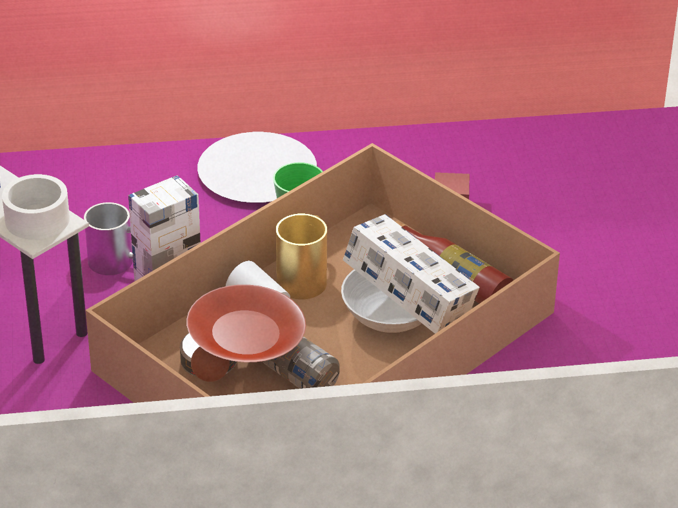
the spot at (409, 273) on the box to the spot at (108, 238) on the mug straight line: 0.49 m
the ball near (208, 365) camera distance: 2.86 m
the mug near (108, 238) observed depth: 3.08 m
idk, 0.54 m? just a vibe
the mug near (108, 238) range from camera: 3.08 m
